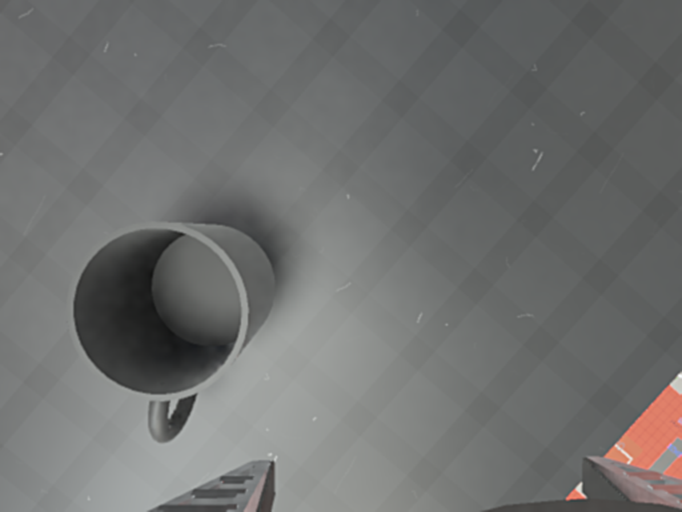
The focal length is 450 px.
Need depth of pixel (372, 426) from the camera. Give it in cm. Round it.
31

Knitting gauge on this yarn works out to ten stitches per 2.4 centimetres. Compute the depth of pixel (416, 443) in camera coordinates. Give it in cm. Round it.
31

